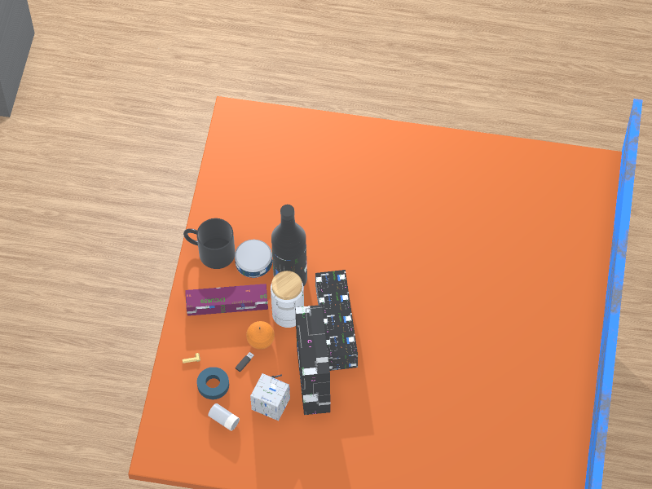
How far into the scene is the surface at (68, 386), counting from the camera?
Roughly 17.6 feet.
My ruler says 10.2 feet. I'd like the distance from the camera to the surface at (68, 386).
10.2 feet.
